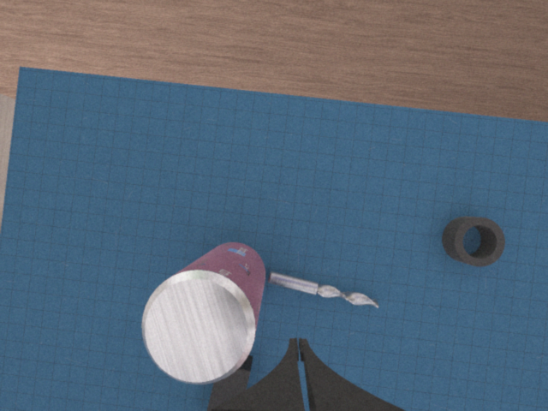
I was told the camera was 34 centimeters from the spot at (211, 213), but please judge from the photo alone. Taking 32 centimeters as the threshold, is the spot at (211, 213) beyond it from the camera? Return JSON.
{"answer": false}

